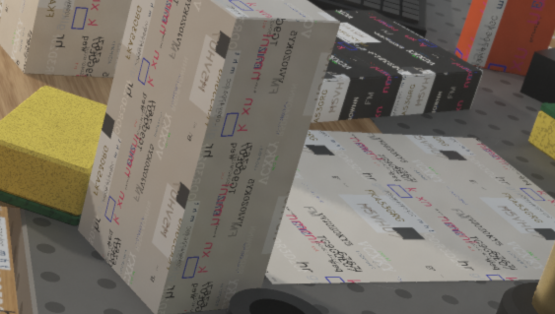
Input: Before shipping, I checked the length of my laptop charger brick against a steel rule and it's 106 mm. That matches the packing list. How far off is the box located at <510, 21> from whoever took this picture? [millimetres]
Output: 1252
